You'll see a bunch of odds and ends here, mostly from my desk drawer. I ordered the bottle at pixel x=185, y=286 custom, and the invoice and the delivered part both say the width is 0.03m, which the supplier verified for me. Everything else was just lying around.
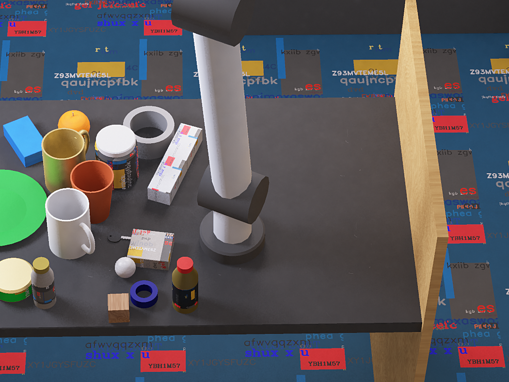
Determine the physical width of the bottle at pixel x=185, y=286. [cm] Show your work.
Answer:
Physical size ≈ 3.0 cm (from the question)
No estimate is needed, so the answer is 3.0 cm.
